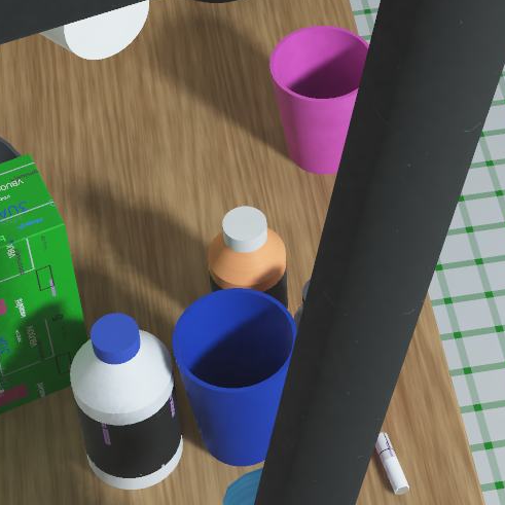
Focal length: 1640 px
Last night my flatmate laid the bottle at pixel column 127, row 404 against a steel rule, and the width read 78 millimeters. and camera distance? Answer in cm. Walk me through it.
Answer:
Physical span ≈ 7.8 cm (given)
Edge pixels: (76, 408), (175, 393)
Span in pixels = √((175 - 76)² + (408 - 393)²) = 100 px
Depth = focal length · physical span / span in pixels = 1640 · 7.8 / 100 = 127.9 cm
